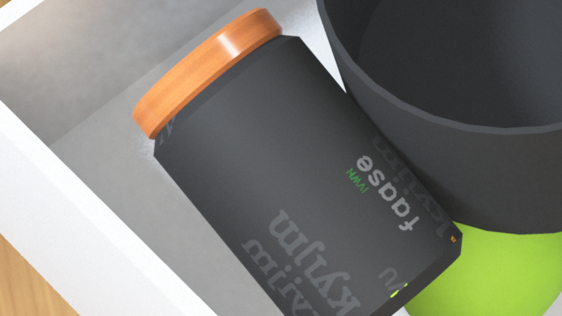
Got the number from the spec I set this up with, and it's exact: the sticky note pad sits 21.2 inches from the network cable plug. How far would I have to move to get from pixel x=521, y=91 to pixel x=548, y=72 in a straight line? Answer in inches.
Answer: ~0.6 inches
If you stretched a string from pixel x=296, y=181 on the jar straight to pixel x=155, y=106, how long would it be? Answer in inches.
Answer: ~2.6 inches
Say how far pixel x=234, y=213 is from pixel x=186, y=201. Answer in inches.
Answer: ~6 inches
